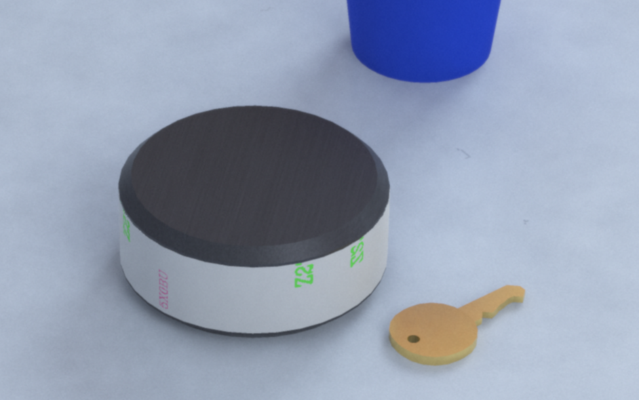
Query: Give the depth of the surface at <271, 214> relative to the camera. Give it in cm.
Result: 93.4cm
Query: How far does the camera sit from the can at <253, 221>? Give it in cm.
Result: 93.1cm
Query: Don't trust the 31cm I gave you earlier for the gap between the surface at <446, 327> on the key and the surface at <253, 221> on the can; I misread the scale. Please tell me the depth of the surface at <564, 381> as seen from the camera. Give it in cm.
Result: 92.6cm
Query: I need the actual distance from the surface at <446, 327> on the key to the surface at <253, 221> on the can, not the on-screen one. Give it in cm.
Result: 6.9cm
